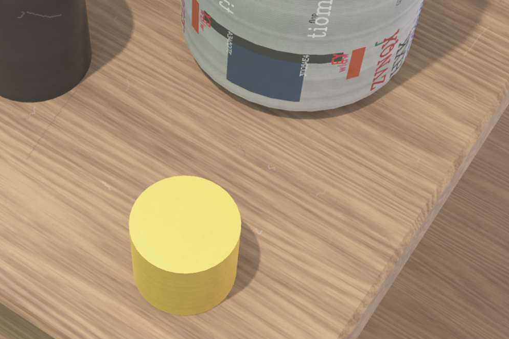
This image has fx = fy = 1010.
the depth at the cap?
255 millimetres
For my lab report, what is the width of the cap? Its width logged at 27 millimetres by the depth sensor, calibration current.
27 millimetres
